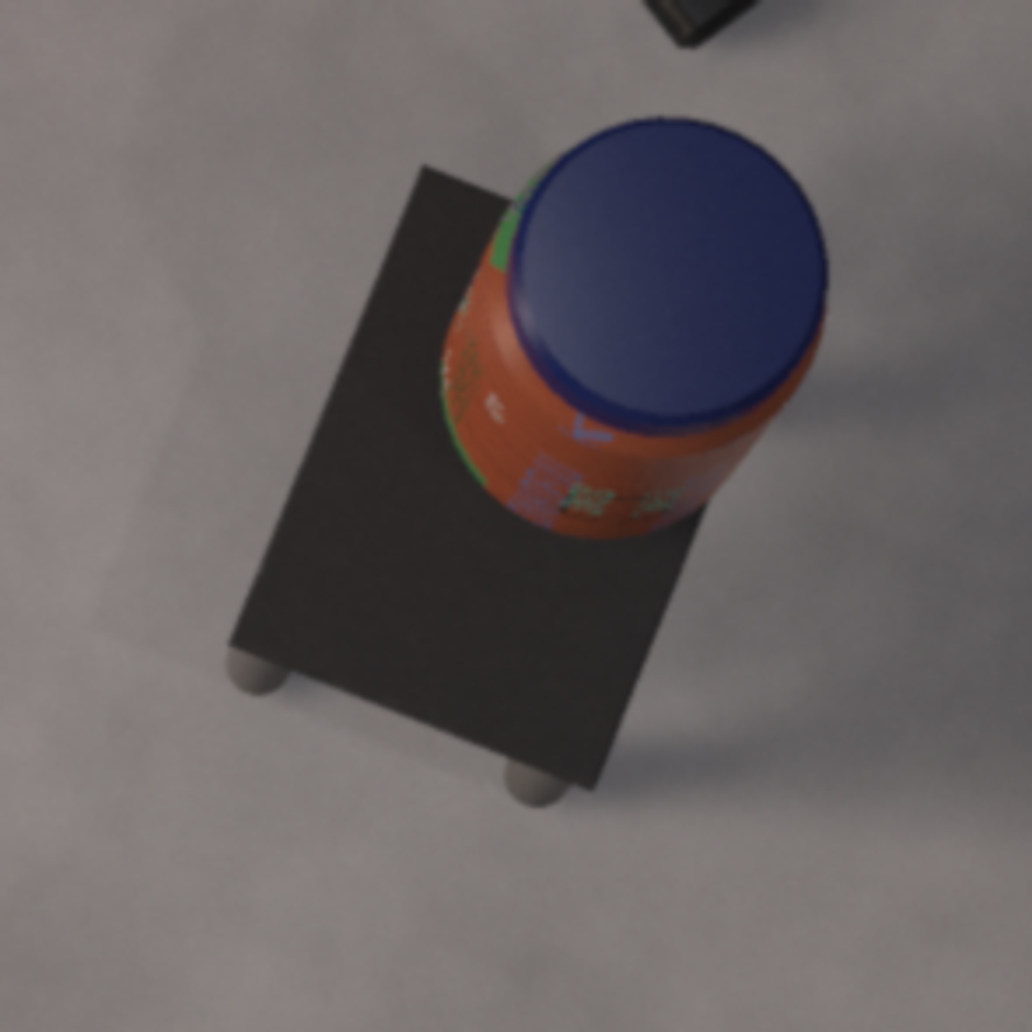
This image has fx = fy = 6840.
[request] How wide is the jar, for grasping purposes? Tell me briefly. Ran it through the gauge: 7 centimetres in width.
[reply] 7 centimetres wide.
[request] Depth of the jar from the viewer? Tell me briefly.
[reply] 140 centimetres from the camera.
